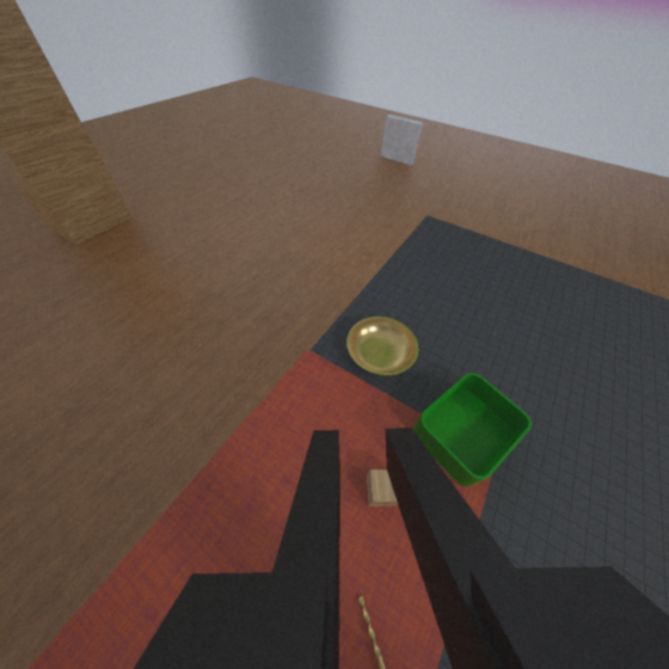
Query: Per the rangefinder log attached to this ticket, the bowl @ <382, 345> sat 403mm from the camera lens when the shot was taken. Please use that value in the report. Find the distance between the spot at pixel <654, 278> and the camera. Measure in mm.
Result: about 1980mm
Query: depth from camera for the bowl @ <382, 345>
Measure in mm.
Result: 403mm
